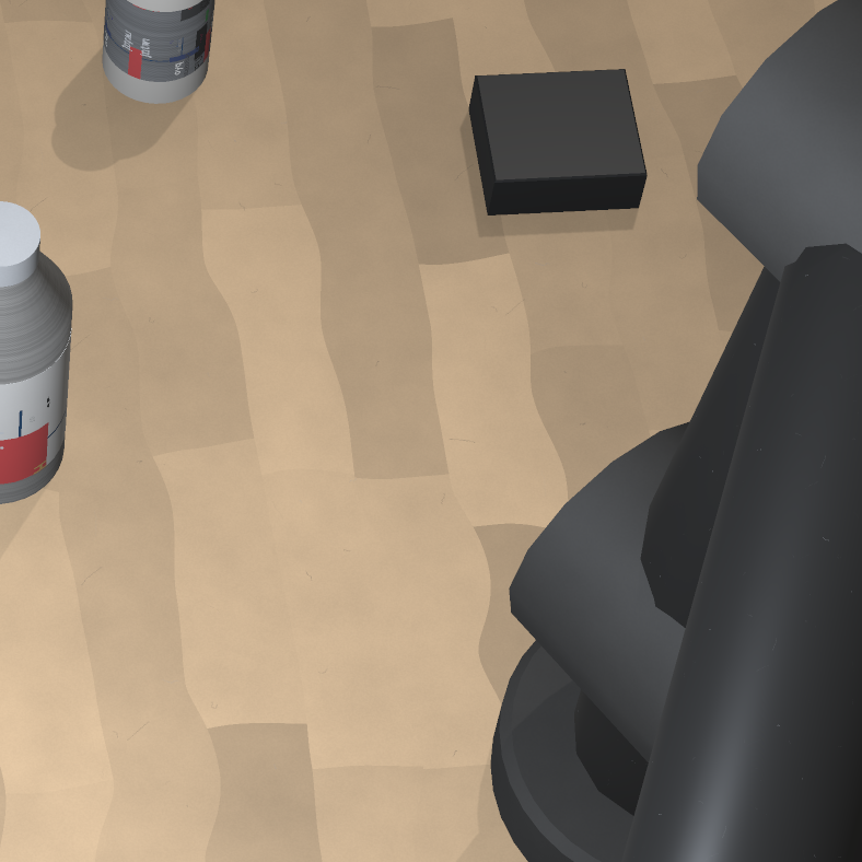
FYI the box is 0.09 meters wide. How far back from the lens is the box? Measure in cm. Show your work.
Real span = 9.0 cm, as given
Endpoints: (474, 146), (639, 137)
Span in the image = √((639 - 474)² + (146 - 137)²) = 165 px
Focal length ≈ 3890 px
Depth = focal length · real span / span in the image = 3890 · 9.0 / 165 = 212.2 cm
